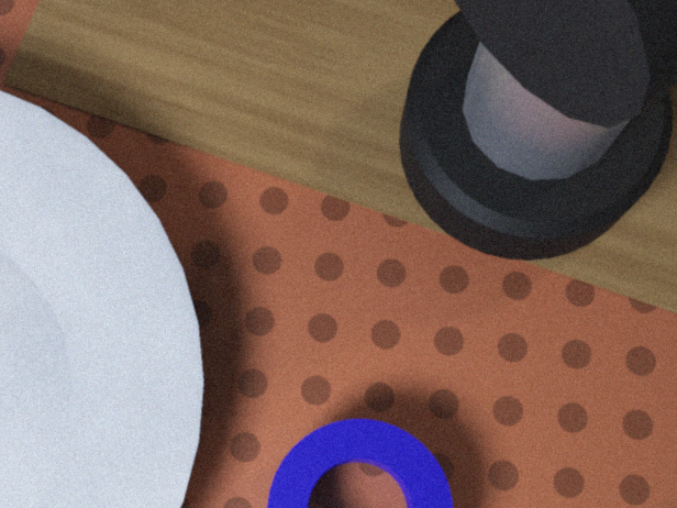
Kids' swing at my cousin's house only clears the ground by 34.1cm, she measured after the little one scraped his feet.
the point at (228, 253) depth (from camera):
35.4cm.
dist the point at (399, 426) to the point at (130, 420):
8.7cm.
